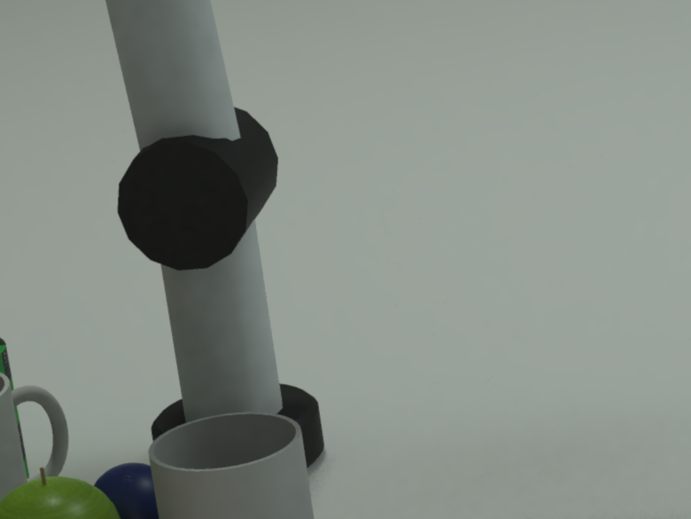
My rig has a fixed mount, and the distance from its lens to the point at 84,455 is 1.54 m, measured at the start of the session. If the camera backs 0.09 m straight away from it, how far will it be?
That comes to 1.63 m.
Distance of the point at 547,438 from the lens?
The distance from the camera to the point at 547,438 is 1.48 m.
